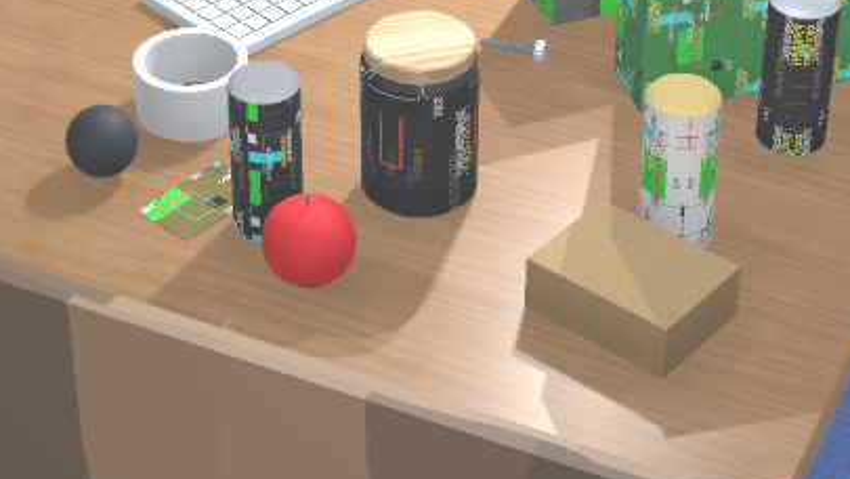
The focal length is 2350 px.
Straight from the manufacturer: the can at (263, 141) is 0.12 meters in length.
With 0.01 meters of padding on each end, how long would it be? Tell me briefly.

That would be 0.14 meters.

